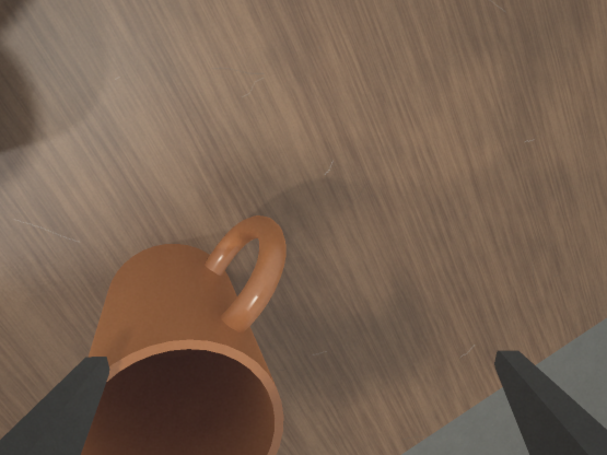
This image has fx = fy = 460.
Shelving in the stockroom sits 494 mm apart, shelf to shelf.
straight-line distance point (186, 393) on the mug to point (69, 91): 149 mm
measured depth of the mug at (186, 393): 215 mm
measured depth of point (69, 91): 209 mm
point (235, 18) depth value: 223 mm
